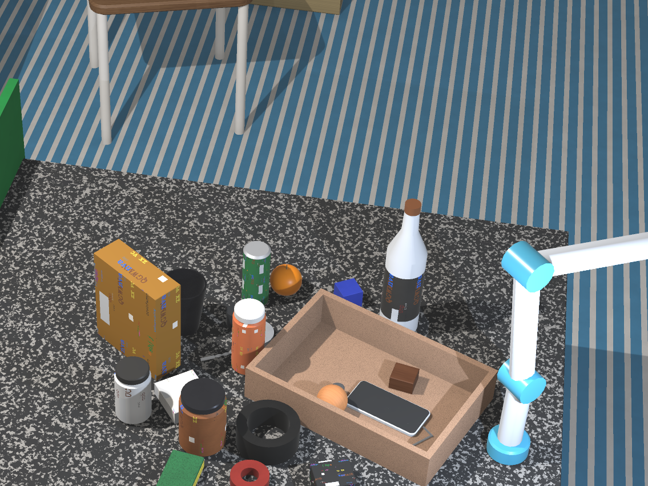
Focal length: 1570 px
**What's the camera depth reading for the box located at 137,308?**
2.83 m

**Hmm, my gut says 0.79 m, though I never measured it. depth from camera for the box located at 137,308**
2.83 m

